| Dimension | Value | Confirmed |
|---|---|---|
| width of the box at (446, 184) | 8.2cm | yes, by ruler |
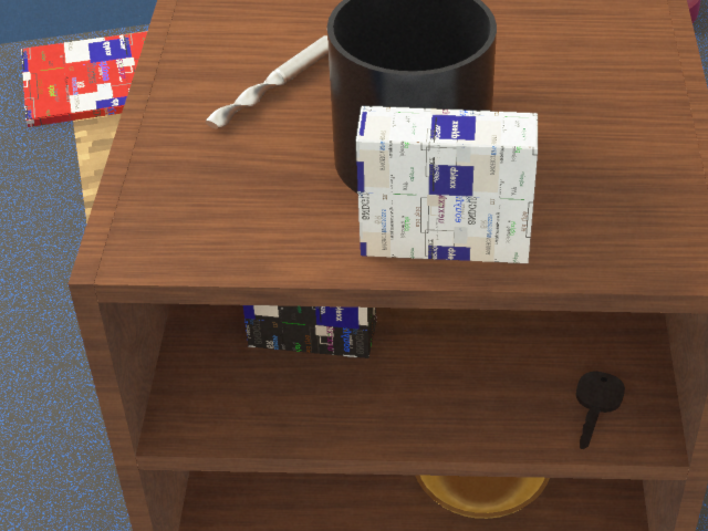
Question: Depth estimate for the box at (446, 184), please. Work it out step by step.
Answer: Real size ≈ 8.2 cm, as given
Edge pixels: (358, 181), (534, 188)
Size in pixels = √((534 - 358)² + (188 - 181)²) = 176 px
Focal length ≈ 1280 px
Distance = focal length × real size / size in pixels = 1280 × 8.2 / 176 = 59.6 cm
